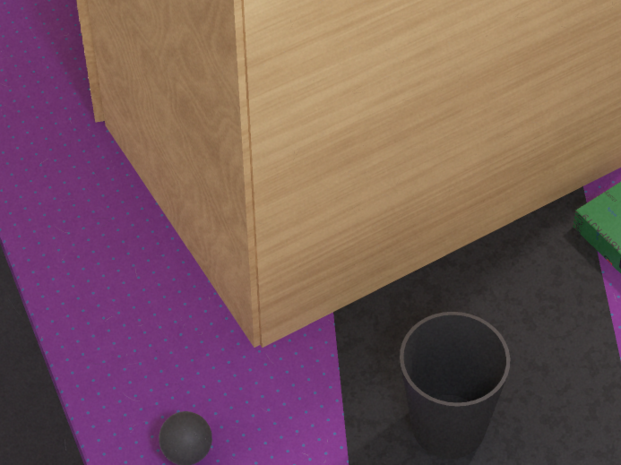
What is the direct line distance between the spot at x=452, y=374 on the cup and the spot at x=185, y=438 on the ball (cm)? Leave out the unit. 22
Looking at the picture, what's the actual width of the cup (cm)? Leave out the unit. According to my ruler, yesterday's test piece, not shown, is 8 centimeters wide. 8
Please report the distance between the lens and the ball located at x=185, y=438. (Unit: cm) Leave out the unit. 150
